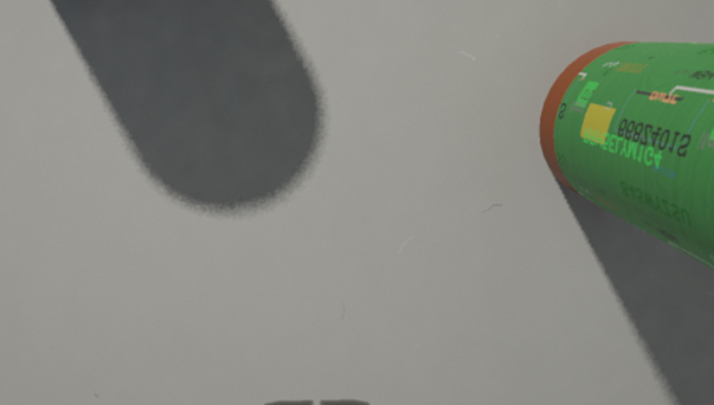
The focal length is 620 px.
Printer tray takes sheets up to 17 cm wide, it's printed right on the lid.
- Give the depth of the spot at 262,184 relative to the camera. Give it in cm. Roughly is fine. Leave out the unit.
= 26
